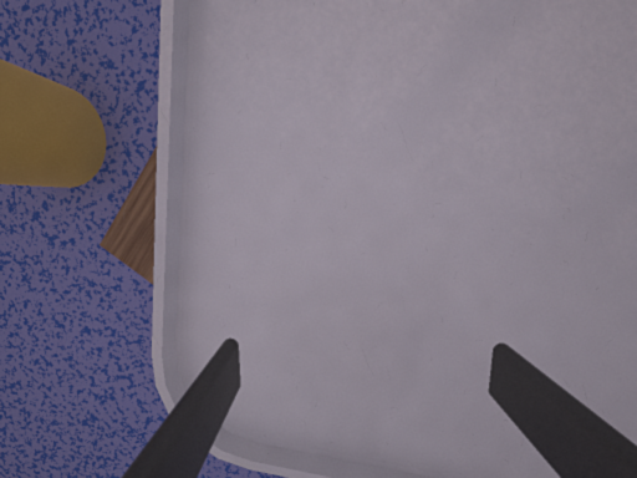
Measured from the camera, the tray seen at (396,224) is 4.2 in away.
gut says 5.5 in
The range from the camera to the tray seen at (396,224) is 4.2 in.
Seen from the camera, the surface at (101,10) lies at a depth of 4.3 in.
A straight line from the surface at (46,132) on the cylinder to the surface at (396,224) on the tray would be 5.5 in long.
